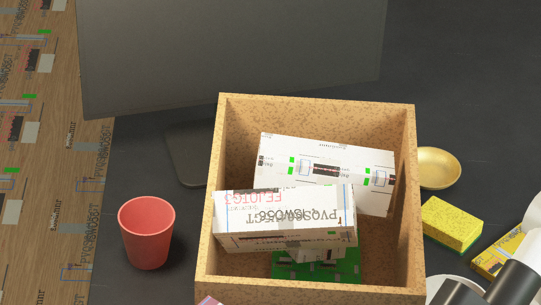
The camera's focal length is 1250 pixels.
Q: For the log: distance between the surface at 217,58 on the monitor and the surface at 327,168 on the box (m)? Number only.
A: 0.31
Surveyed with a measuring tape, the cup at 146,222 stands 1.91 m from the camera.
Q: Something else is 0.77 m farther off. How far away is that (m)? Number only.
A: 2.68
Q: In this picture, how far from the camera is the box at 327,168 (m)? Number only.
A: 1.79
